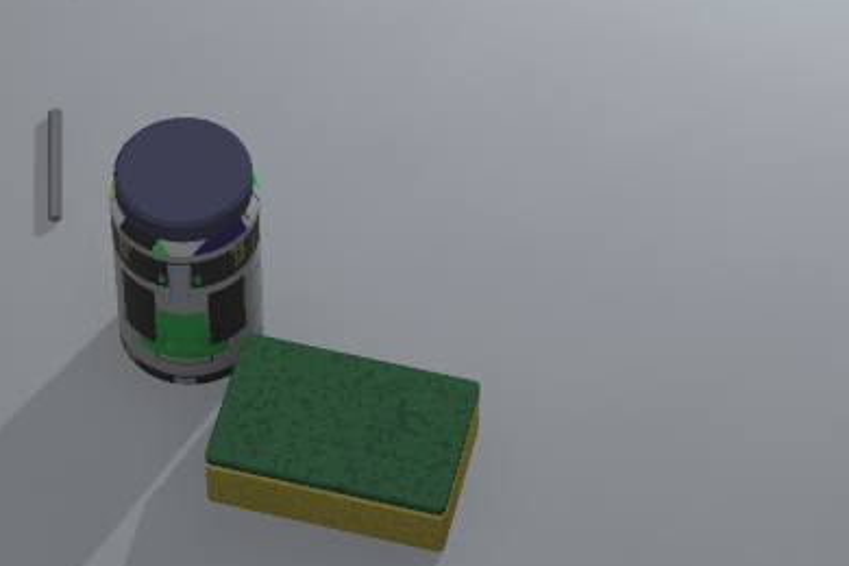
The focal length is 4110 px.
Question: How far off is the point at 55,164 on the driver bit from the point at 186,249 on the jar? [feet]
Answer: Around 0.6 ft, point to point.

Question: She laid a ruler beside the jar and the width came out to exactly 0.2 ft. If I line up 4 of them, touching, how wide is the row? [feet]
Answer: That would be 0.8 ft.

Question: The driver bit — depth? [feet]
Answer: The depth is 6.1 ft.

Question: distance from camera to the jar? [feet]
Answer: That's 5.6 ft.

